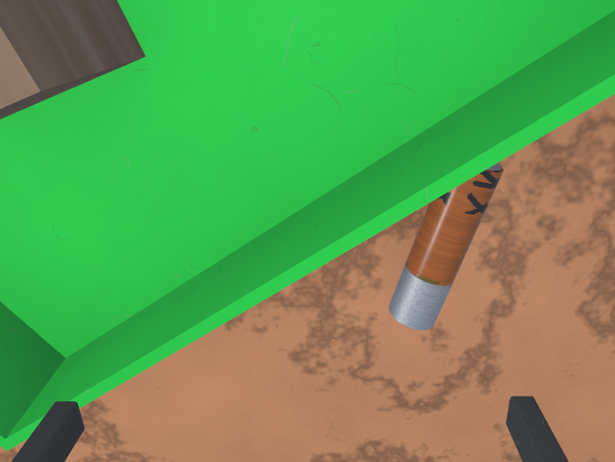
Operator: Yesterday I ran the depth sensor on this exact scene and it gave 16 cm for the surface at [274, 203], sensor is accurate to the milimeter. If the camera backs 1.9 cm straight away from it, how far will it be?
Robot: 17.9 cm
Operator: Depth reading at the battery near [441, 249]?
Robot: about 14.9 cm
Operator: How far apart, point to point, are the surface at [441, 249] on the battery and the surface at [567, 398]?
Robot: about 10.1 cm
